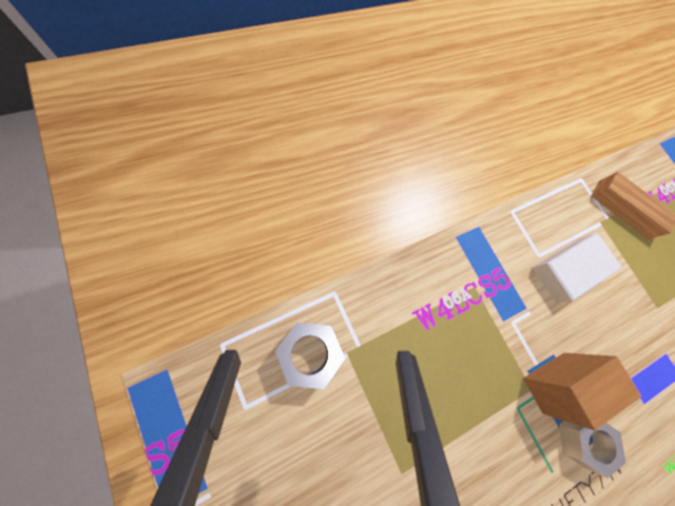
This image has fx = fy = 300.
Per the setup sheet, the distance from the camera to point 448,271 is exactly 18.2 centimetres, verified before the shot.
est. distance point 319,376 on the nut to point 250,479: 5.7 centimetres
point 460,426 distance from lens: 16 centimetres
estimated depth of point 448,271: 18.2 centimetres
